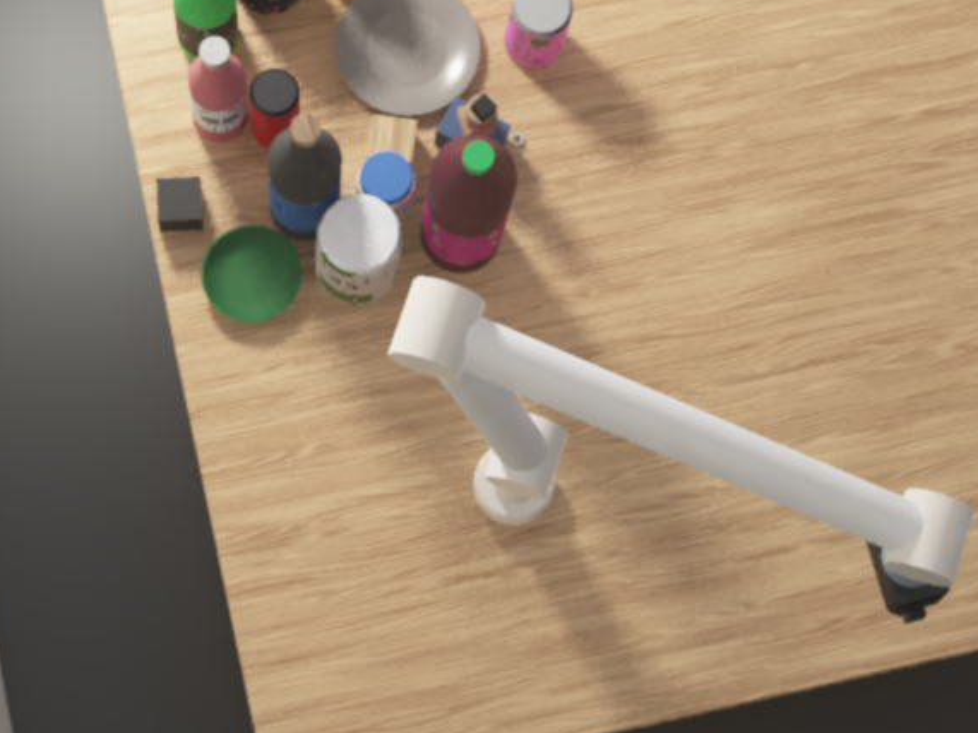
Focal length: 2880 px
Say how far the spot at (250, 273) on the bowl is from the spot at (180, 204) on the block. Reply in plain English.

It's about 0.1 meters.

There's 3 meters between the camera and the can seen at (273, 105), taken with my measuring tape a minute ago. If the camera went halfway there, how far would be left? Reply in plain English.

Going by the figure you gave, it's 1.5 meters.

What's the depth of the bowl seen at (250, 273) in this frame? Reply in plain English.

The camera is 3.1 meters from the bowl seen at (250, 273).

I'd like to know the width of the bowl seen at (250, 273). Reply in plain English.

0.1 meters wide.

